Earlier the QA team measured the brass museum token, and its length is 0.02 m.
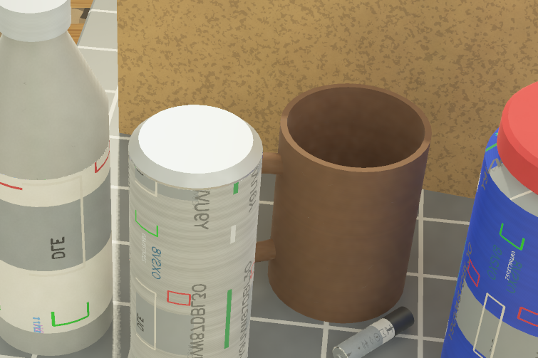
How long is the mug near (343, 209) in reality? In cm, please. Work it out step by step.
Depth ≈ 61.2 cm
Opposite edges: (315, 319), (358, 84)
Apparent size = √((358 - 315)² + (319 - 84)²) = 239 px
Focal length ≈ 1290 px
Real size = depth × apparent size / focal length = 61.2 × 239 / 1290 = 11.3 cm
